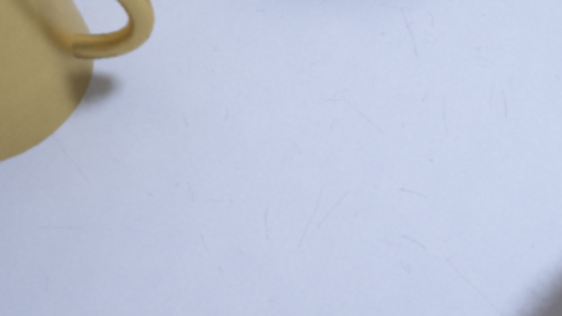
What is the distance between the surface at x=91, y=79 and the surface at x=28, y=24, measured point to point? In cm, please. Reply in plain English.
The distance is about 5.5 centimeters.
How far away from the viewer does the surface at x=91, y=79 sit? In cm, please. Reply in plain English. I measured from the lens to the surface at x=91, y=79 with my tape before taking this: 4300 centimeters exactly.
It looks closer to 31.9 centimeters, so I'd double-check that 4300 centimeters.
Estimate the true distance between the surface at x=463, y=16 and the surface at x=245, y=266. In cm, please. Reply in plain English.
Around 13.6 centimeters, point to point.
